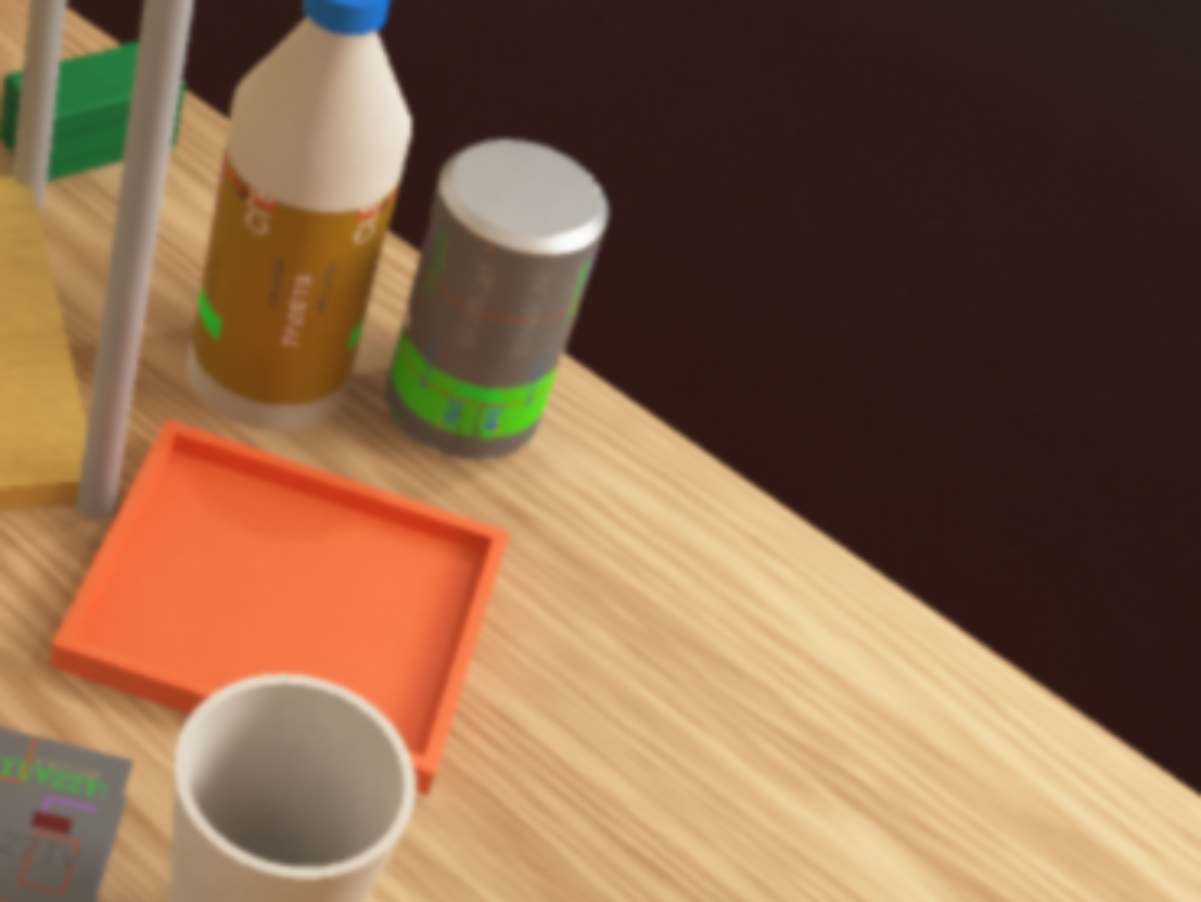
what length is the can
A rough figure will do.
5 inches, roughly.
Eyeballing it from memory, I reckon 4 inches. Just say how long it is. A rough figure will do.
That's around 5 inches.
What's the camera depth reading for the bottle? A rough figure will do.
I'd say 32 inches.
